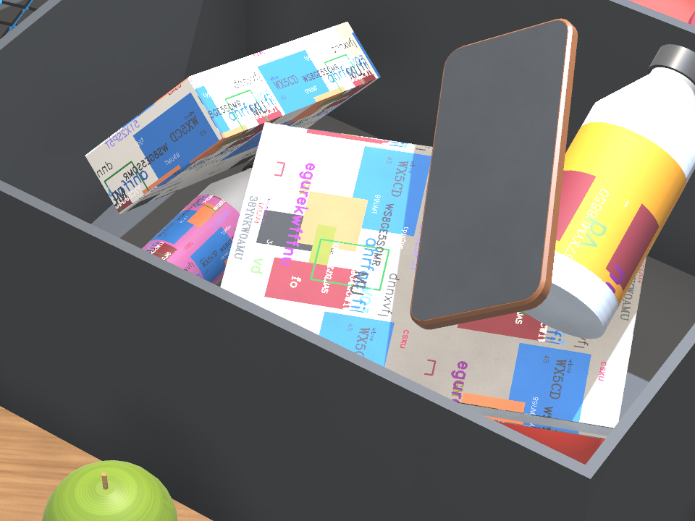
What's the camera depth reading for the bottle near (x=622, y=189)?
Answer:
107.4 cm
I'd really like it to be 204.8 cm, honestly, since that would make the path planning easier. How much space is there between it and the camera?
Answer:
107.4 cm
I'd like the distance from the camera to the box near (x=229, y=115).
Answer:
116.8 cm
